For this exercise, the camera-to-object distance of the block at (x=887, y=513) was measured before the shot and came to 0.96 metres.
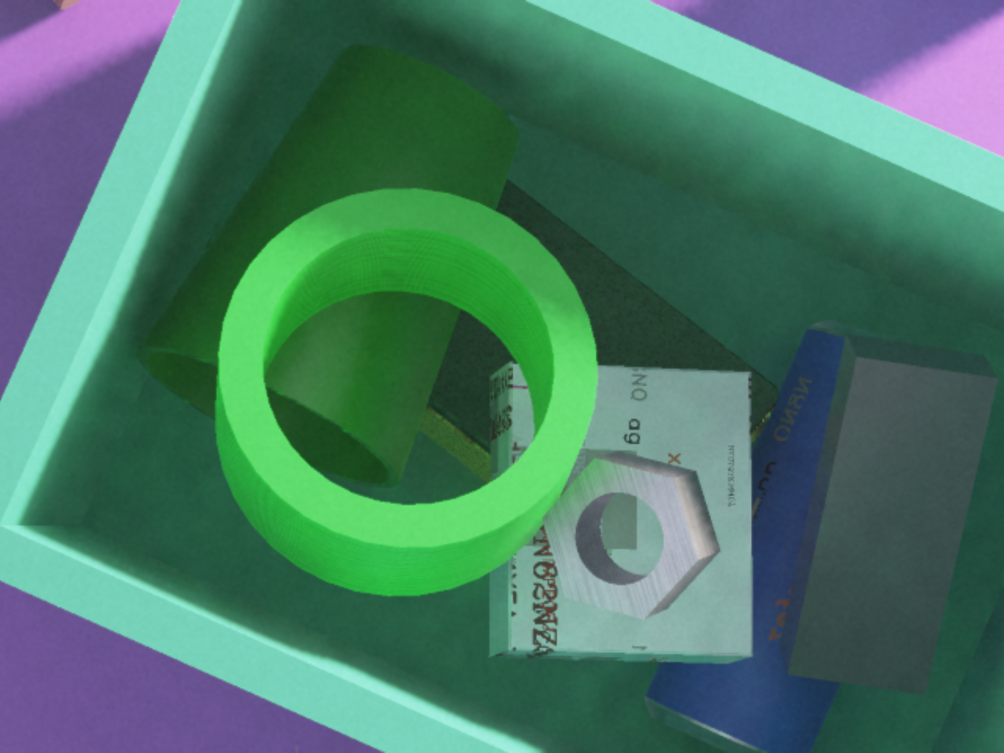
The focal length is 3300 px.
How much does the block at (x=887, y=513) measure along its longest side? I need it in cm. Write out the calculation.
Depth ≈ 96.0 cm (as stated)
Edges: (851, 683), (924, 347)
Span in the image = √((924 - 851)² + (683 - 347)²) = 344 px
True span = depth × span in the image / focal length = 96.0 × 344 / 3300 = 10.0 cm
